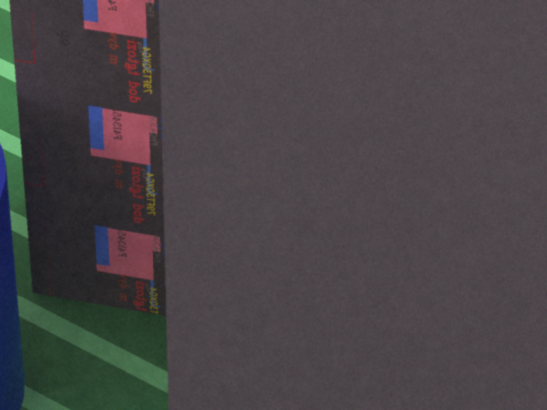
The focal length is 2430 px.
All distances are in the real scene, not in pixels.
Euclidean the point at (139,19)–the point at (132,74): 23 mm
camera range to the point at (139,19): 748 mm
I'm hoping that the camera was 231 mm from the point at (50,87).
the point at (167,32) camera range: 523 mm
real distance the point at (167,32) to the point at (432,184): 69 mm
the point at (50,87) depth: 776 mm
